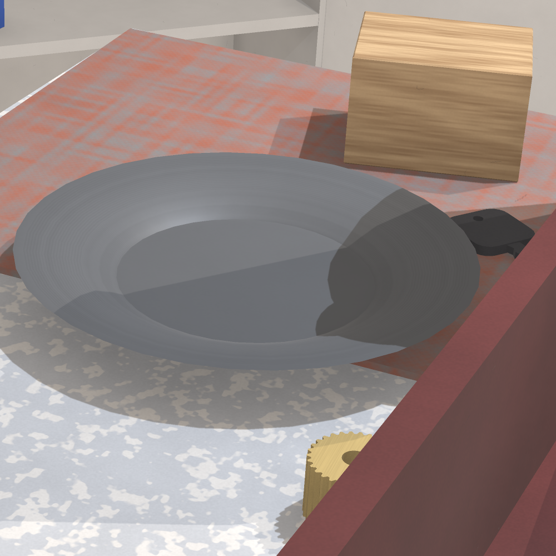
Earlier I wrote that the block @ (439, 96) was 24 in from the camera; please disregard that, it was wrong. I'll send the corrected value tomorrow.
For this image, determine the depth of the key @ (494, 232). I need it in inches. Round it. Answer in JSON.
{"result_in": 25}

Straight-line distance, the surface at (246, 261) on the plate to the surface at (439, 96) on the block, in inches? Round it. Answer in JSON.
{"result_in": 5}

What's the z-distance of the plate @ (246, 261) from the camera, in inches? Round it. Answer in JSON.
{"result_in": 24}

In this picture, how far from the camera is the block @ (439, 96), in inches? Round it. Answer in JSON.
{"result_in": 26}

